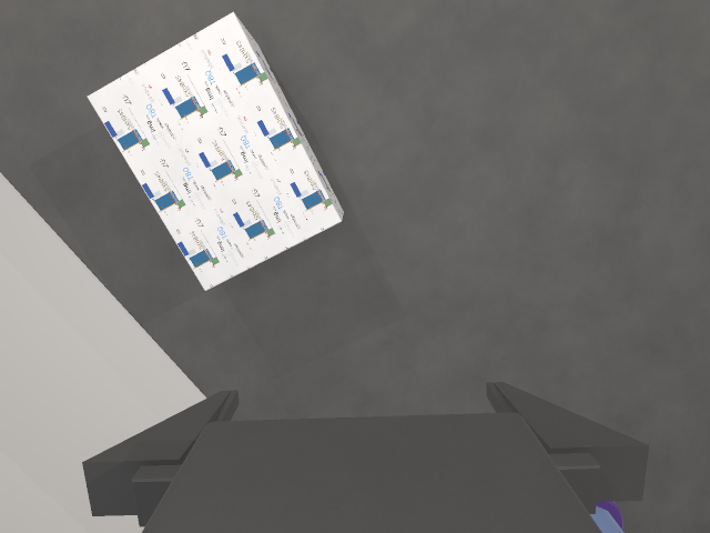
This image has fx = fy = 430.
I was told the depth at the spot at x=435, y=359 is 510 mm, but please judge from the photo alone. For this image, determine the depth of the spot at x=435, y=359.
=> ~501 mm
